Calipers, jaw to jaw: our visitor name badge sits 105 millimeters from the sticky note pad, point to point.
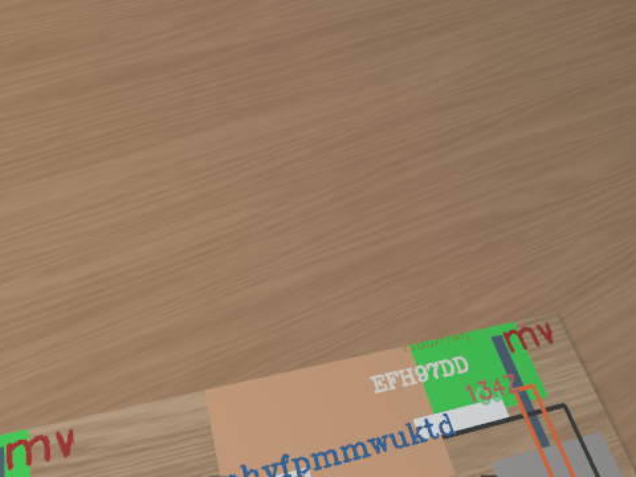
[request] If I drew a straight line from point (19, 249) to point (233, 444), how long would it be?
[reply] 156 millimeters
